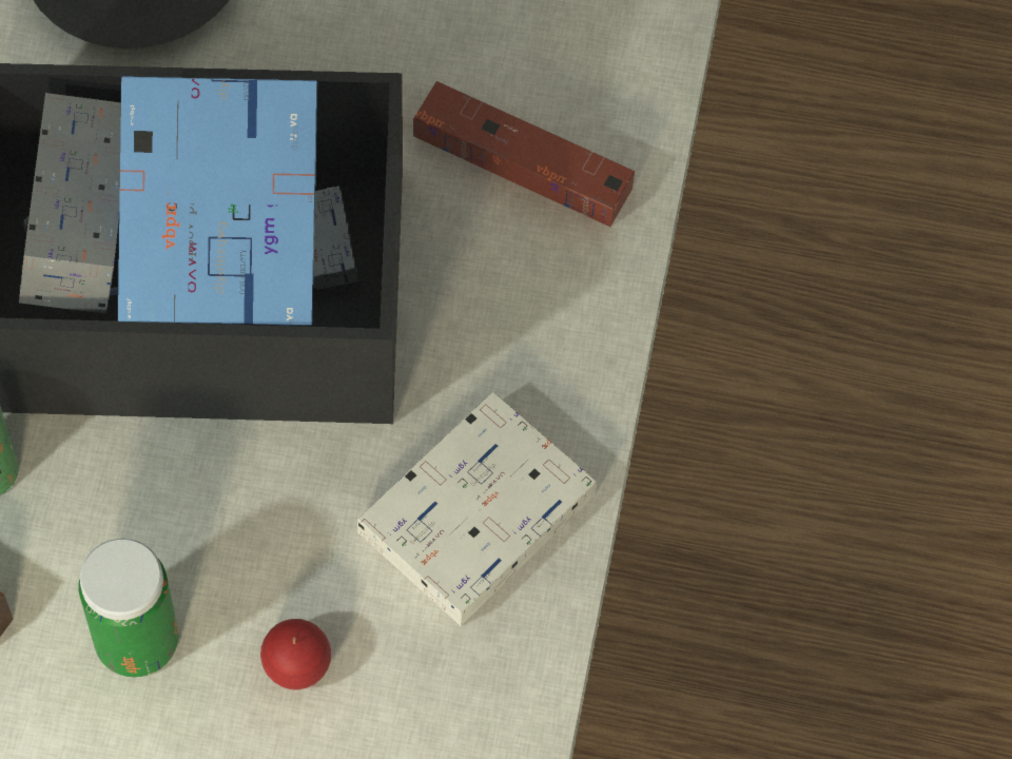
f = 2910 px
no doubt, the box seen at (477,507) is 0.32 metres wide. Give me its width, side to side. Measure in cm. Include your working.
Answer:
Physical span = 32.0 cm (given)
There's nothing to calculate: the width is 32.0 cm.
